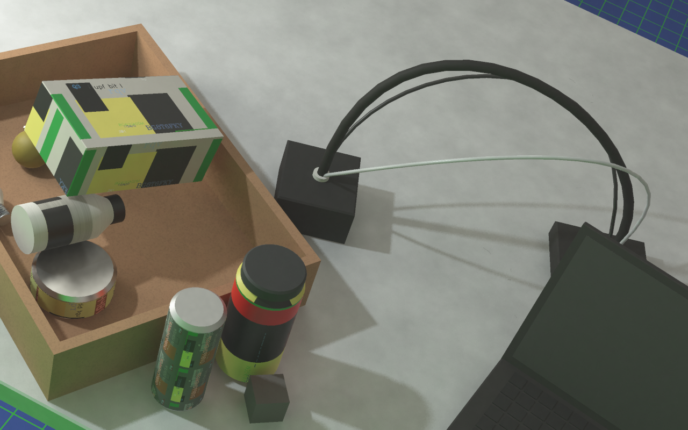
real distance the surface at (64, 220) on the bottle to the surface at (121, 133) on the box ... 10.4 centimetres
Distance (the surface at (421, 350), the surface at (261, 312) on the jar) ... 24.2 centimetres
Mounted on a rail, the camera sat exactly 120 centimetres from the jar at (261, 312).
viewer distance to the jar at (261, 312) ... 120 centimetres
